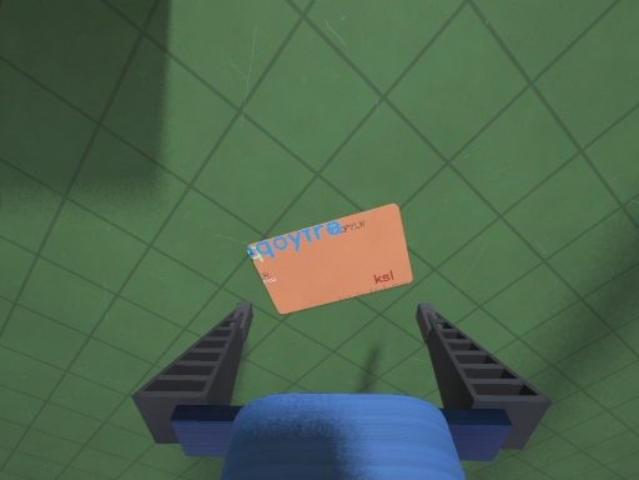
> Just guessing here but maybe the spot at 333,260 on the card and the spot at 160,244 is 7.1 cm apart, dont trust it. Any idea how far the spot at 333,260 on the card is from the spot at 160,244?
9.7 cm
